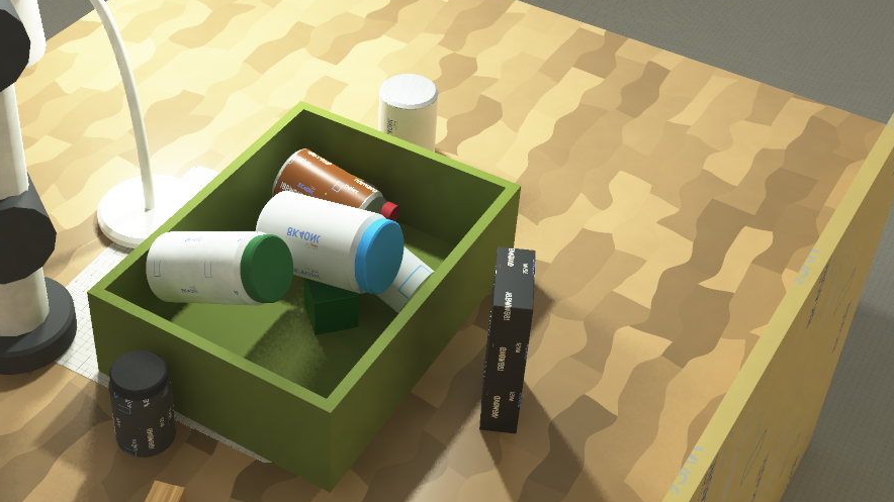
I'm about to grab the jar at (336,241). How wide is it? around 8 centimeters
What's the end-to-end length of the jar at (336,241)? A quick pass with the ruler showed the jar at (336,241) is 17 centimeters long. 17 centimeters
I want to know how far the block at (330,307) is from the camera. around 162 centimeters
